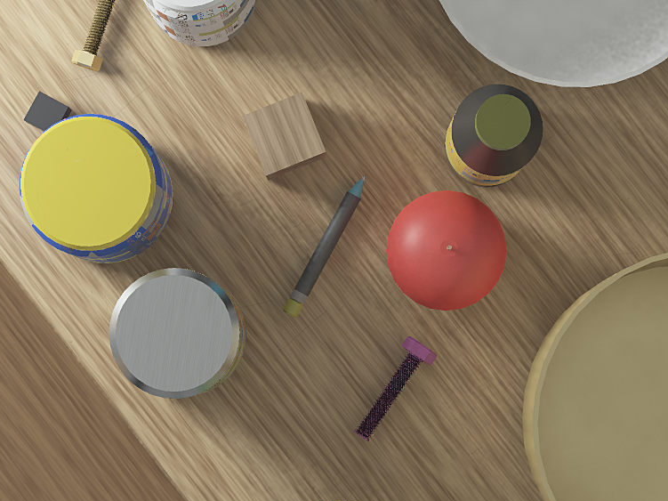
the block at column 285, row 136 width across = 0.04 m.
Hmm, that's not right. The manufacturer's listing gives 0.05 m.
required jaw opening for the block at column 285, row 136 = 0.05 m.
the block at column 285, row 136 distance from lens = 1.94 m.
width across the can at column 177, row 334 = 0.1 m.
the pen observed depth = 1.98 m.
